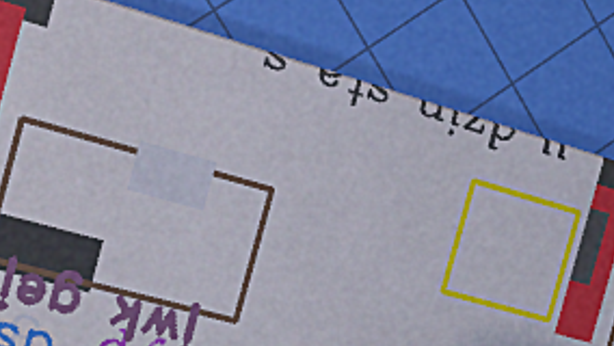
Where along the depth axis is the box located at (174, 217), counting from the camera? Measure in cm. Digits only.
17.2
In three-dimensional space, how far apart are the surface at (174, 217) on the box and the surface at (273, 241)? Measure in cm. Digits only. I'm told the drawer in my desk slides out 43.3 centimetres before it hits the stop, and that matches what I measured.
2.6
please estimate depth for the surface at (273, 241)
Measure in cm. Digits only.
18
